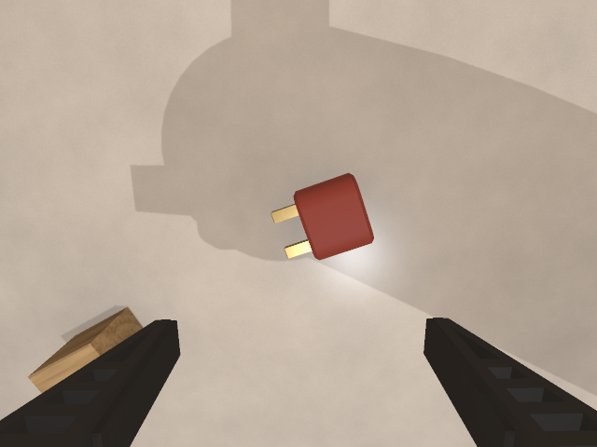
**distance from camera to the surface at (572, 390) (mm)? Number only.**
233

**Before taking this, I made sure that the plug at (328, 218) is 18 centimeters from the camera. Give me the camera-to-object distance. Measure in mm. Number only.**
180

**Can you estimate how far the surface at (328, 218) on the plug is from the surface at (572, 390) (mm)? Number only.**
204

